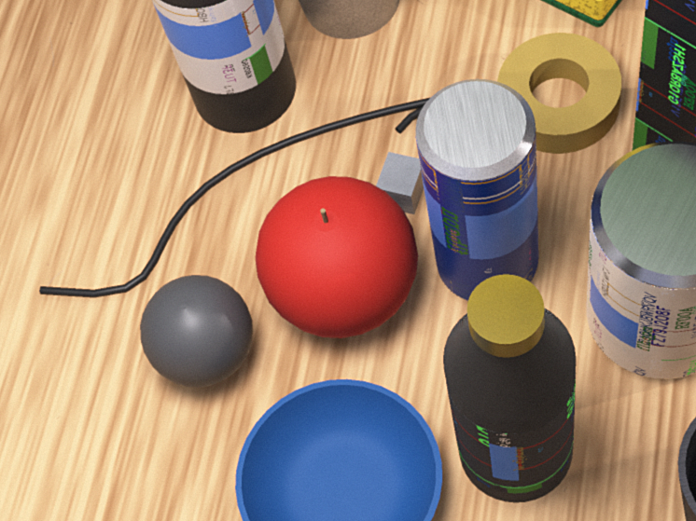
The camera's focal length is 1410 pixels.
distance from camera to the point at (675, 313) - 62.7 centimetres
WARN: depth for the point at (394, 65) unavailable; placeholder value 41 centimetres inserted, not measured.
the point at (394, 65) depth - 80.5 centimetres
